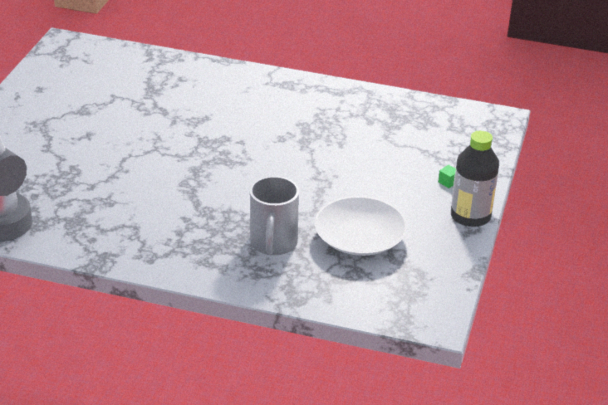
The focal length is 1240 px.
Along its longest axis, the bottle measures 14 cm.
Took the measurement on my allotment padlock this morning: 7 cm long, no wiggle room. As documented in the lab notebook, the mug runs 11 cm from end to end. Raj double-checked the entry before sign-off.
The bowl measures 13 cm across.
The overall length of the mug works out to 11 cm.
